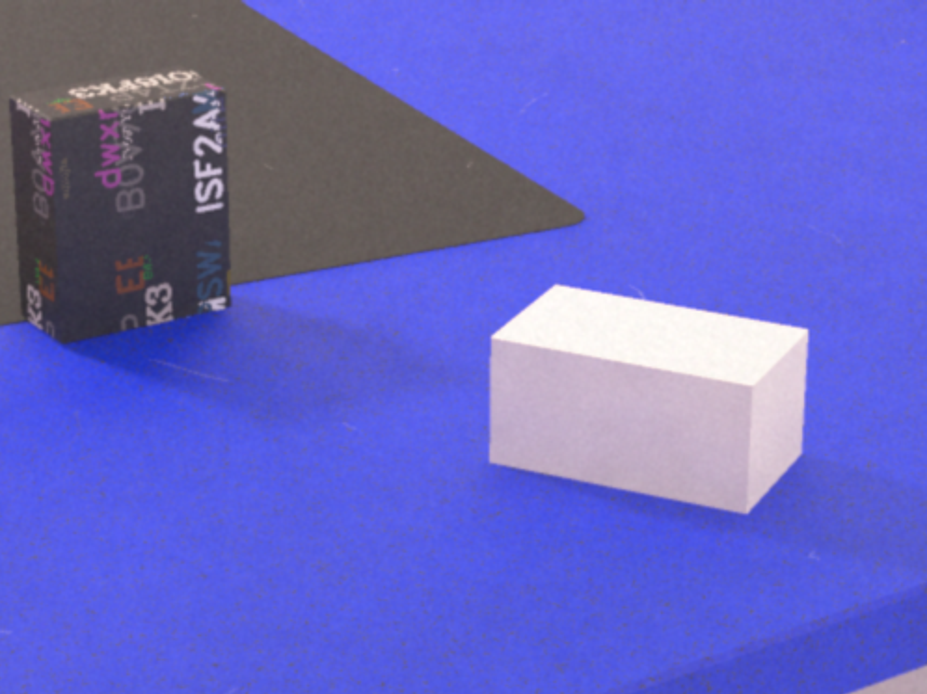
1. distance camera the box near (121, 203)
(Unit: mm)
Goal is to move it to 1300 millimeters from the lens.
About 1061 millimeters.
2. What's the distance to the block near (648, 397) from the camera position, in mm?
About 956 millimeters.
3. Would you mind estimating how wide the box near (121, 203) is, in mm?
About 74 millimeters.
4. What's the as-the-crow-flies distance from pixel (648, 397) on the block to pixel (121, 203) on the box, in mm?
About 219 millimeters.
